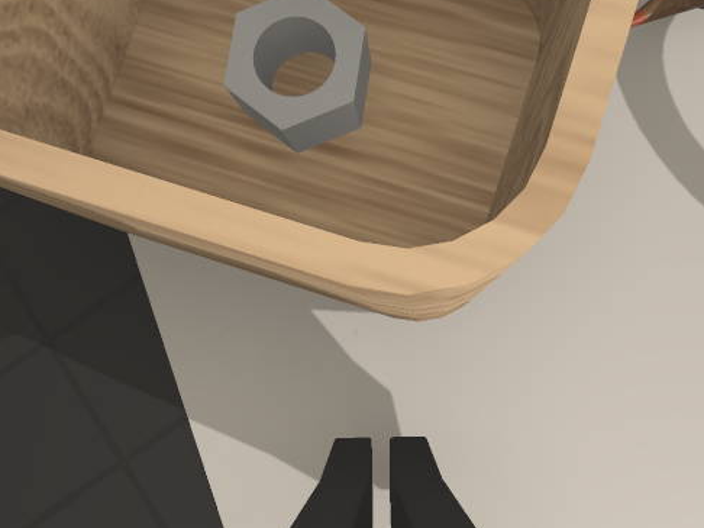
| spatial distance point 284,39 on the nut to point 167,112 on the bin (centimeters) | 3.9 |
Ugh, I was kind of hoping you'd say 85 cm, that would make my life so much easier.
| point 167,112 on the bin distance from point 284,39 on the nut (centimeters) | 3.9 |
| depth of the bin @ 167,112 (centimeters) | 16 |
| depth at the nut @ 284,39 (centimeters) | 14.9 |
